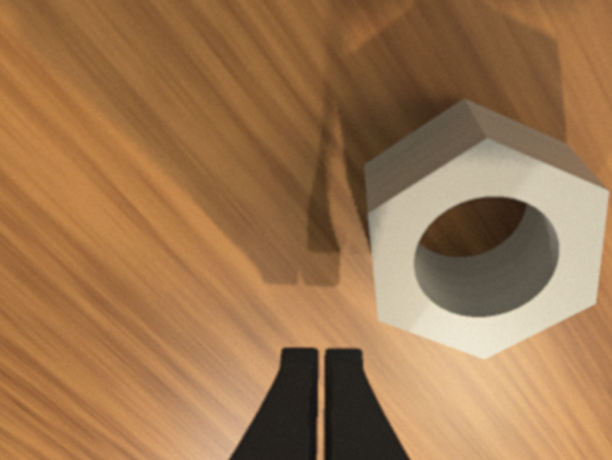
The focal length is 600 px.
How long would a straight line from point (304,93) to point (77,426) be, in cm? 10.6 cm
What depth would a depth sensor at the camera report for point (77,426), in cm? 15.8 cm
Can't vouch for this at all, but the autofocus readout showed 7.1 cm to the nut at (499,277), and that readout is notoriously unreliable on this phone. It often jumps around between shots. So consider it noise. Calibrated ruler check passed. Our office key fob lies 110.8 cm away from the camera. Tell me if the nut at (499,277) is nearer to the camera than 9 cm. nope
